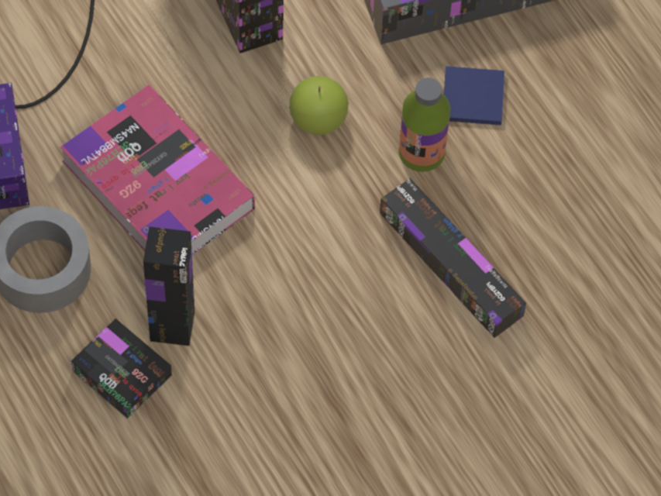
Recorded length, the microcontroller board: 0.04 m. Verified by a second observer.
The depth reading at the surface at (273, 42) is 3.2 m.
